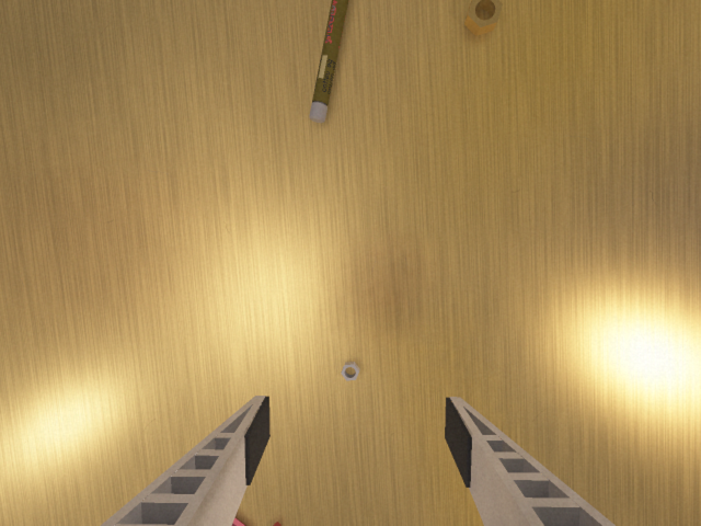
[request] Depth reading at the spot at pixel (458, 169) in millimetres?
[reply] Roughly 205 millimeters.
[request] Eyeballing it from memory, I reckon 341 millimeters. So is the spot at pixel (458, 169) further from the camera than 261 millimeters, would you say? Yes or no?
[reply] no
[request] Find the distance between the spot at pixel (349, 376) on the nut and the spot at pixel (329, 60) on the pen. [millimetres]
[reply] 180 millimeters
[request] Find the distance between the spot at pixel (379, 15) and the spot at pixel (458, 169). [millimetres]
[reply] Roughly 96 millimeters in a straight line.
